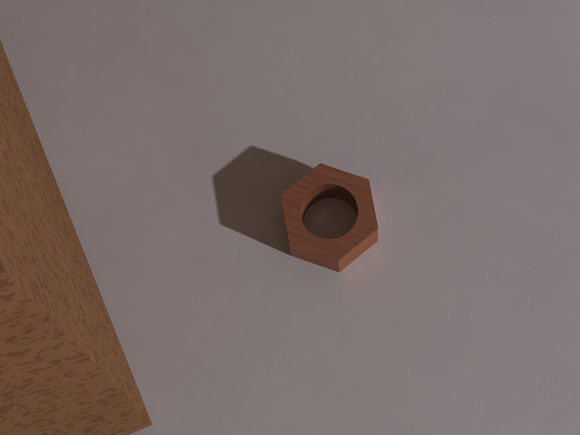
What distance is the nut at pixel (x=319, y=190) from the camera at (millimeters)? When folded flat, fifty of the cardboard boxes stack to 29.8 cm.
around 538 mm
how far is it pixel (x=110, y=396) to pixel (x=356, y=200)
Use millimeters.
around 122 mm
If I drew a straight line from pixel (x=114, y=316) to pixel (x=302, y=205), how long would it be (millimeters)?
around 80 mm
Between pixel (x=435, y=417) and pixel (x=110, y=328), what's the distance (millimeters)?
around 119 mm
